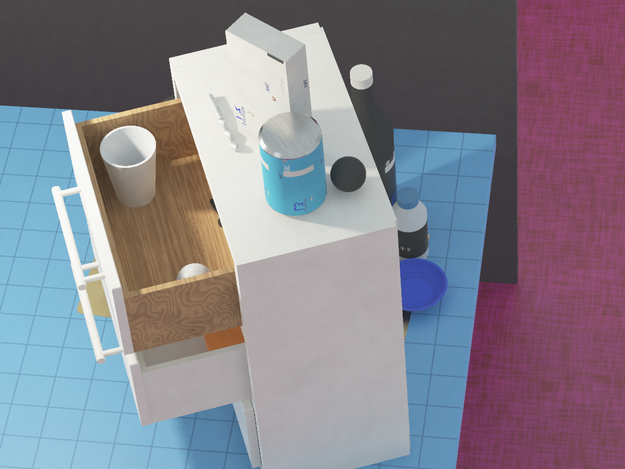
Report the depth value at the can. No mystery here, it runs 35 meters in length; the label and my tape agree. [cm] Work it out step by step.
35 meters can't be right, so I'll go by the picture.
True size ≈ 12.5 cm
Endpoints: (287, 112), (299, 215)
Apparent size = √((299 - 287)² + (215 - 112)²) = 104 px
Focal length ≈ 2550 px
Distance = focal length × true size / apparent size = 2550 × 12.5 / 104 = 306.5 cm
